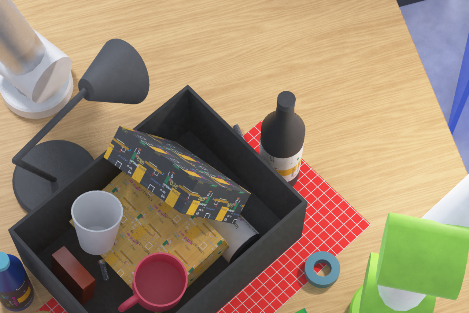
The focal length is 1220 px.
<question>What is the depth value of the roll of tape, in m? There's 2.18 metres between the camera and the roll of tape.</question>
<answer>2.18 meters</answer>
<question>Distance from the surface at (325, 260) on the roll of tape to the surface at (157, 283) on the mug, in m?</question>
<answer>0.32 meters</answer>
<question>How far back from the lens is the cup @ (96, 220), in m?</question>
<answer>2.1 meters</answer>
